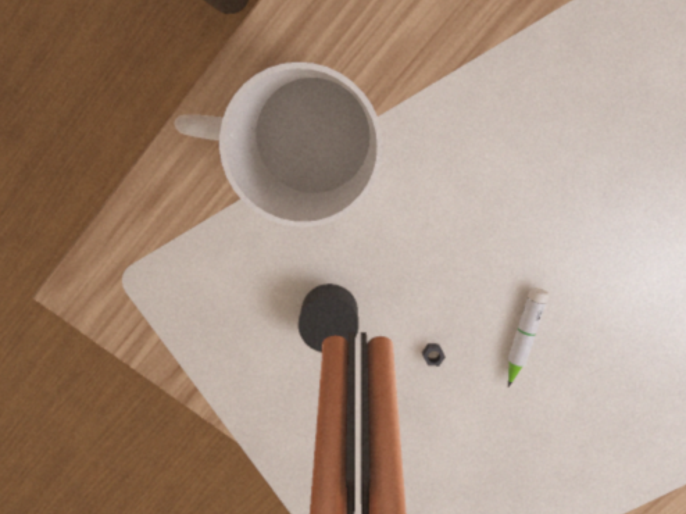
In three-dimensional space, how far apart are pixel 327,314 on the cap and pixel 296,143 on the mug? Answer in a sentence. That's roughly 127 mm.
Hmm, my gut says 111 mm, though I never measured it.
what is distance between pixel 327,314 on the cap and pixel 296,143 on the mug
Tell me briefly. Looks like 127 mm.
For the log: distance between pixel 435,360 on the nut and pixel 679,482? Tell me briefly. Looks like 254 mm.
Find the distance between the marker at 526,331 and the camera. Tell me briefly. 400 mm or so.
